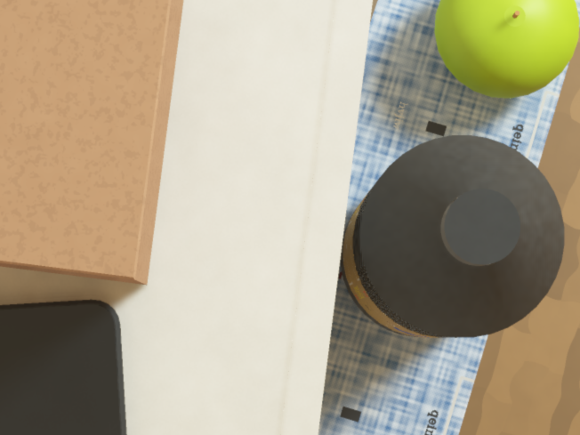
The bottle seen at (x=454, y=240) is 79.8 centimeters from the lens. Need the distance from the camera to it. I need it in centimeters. 79.8
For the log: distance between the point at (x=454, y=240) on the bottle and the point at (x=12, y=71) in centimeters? 19
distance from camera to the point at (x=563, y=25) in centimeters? 105.5
